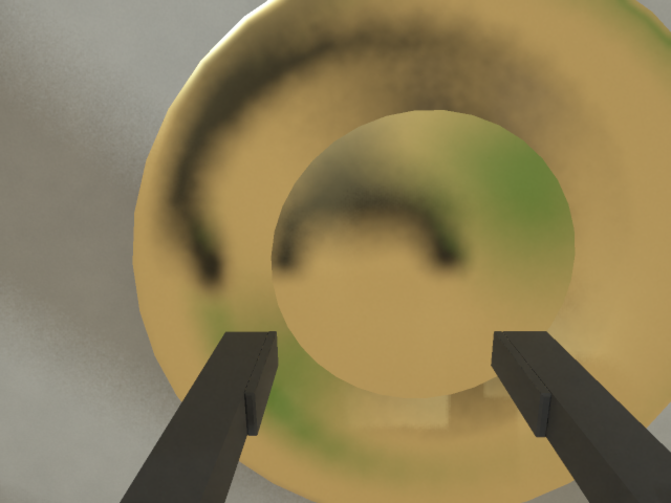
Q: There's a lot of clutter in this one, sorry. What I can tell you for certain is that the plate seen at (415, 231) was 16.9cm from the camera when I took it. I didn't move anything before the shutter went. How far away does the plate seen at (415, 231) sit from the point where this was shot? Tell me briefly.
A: The distance from the camera to the plate seen at (415, 231) is 16.9cm.
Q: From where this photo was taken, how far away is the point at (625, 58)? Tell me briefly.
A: The point at (625, 58) has a depth from the camera of 13.7cm.
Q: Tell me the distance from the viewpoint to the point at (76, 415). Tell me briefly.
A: Relative to the camera, the point at (76, 415) sits at a depth of 20cm.
